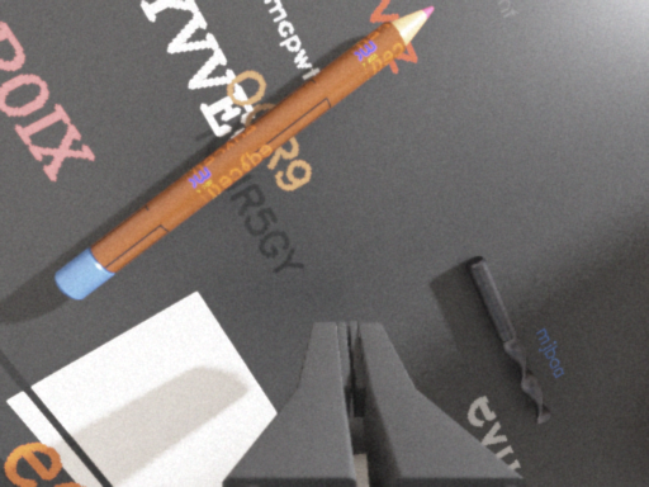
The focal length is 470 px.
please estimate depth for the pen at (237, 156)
11.8 centimeters
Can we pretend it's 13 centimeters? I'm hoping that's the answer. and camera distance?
11.8 centimeters
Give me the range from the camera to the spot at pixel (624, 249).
15.7 centimeters
